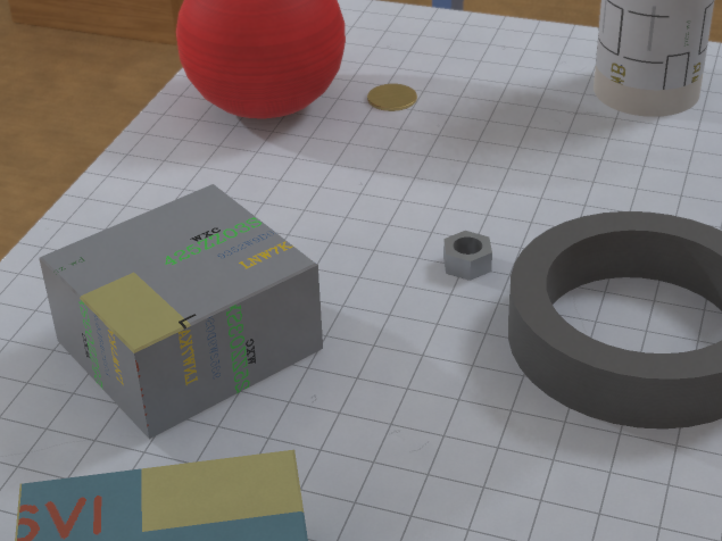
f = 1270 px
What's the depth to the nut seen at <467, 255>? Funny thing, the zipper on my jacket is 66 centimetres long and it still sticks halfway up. About 52.7 centimetres.
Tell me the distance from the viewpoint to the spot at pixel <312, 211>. About 57.3 centimetres.
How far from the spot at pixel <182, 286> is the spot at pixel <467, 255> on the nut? About 12.7 centimetres.
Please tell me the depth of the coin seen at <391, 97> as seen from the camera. About 65 centimetres.
